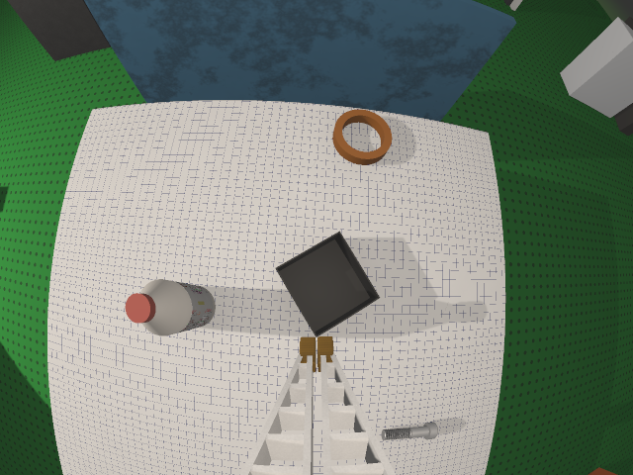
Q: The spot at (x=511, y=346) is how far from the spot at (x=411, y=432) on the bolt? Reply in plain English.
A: Roughly 97.4 centimetres in a straight line.
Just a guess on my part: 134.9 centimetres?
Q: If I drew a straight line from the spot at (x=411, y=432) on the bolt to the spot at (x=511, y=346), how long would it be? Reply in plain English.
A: About 97.4 centimetres.
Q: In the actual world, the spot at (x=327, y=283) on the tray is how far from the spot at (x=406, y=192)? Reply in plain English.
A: That's roughly 21 centimetres.
